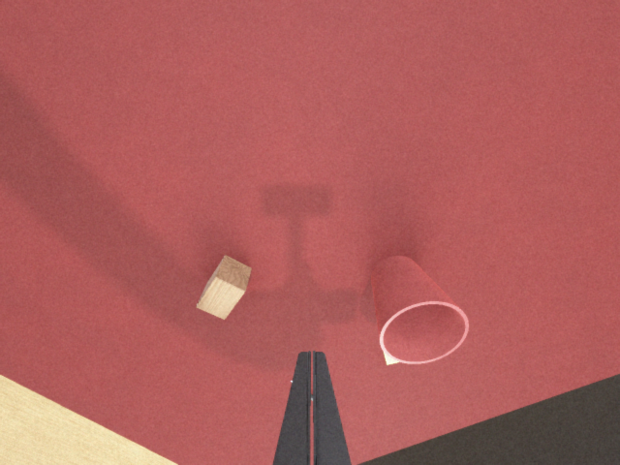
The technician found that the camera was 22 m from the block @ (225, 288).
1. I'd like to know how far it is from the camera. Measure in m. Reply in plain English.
22 m can't be right. It looks like about 0.28 m.
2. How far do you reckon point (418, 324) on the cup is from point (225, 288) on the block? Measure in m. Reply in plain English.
The distance is about 0.21 m.
